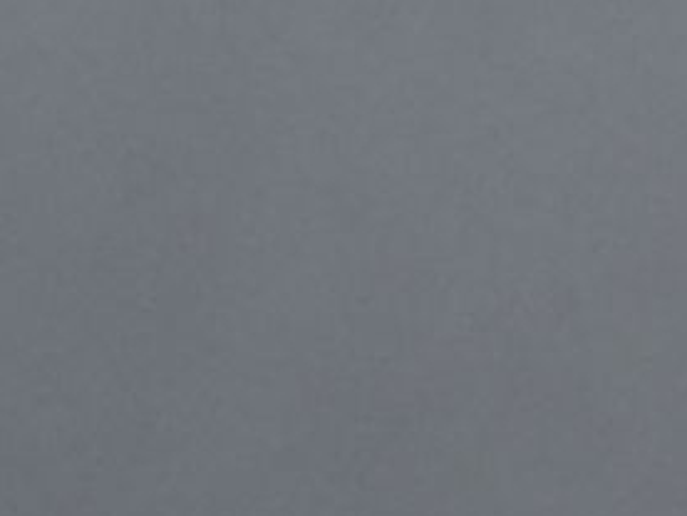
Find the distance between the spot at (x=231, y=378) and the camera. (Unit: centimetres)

36

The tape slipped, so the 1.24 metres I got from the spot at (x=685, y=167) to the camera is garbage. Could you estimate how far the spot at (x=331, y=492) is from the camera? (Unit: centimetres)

37.6

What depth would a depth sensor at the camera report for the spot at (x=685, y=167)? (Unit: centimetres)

35.4

